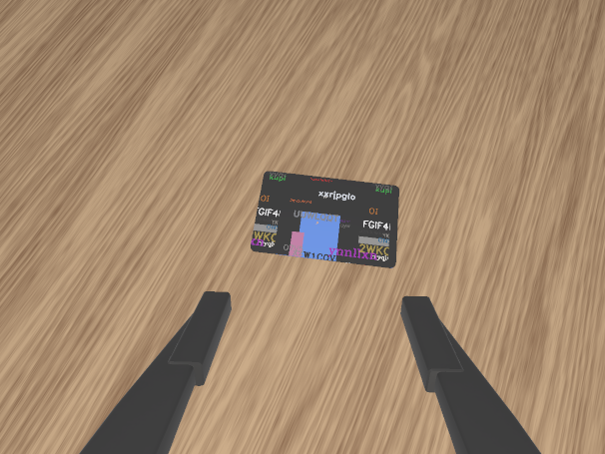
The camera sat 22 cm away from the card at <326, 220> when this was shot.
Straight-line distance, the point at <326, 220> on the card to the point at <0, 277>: 18.3 cm.
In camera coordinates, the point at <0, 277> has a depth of 21 cm.
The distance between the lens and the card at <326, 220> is 22 cm.
